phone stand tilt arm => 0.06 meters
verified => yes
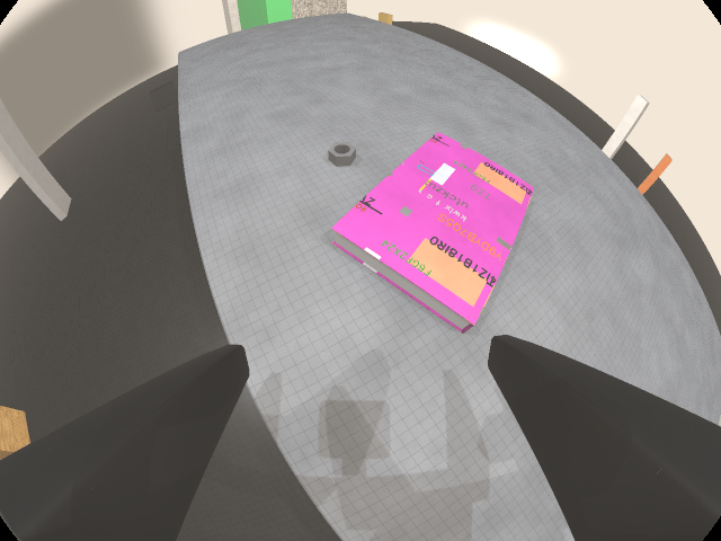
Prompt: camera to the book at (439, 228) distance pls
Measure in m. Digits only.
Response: 0.21

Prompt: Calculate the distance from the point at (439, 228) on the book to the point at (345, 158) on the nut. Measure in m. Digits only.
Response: 0.12

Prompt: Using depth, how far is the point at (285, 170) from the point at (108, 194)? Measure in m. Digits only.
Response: 1.95

